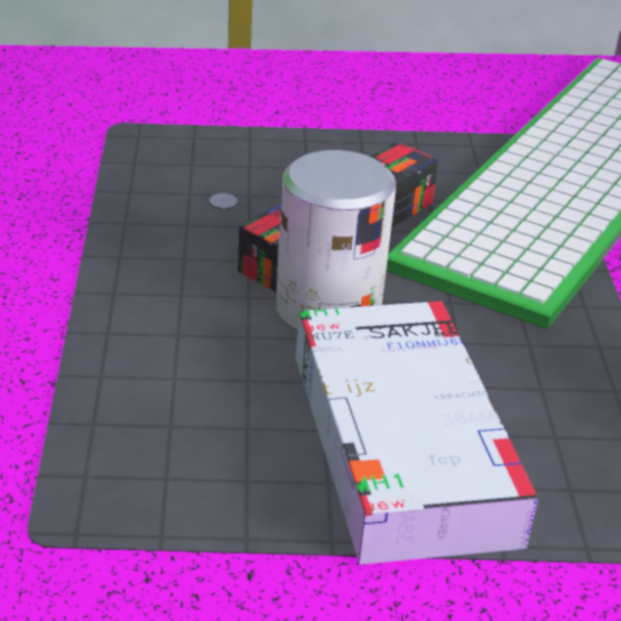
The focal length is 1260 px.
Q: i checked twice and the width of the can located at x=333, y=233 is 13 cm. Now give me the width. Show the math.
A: True span = 13.0 cm, as given
So the width is 13.0 cm.
